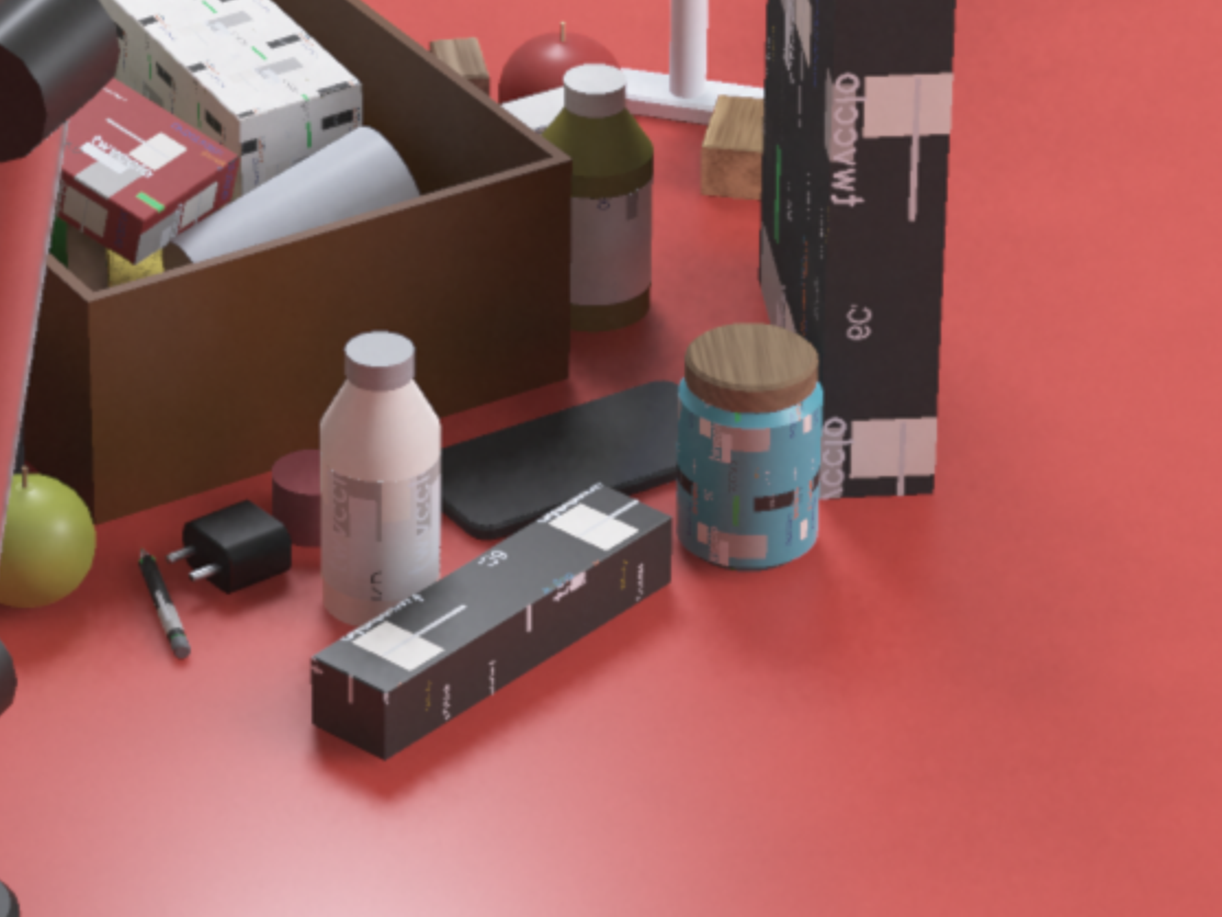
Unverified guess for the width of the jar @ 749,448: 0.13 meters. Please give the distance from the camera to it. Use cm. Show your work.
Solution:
Physical size ≈ 6.3 cm
Edges: (679, 445), (819, 449)
Size in pixels = sqrt((819 - 679)^2 + (449 - 445)^2) = 140 px
Focal length ≈ 6230 px
Distance = focal length * physical size / size in pixels = 6230 * 6.3 / 140 = 280.4 cm
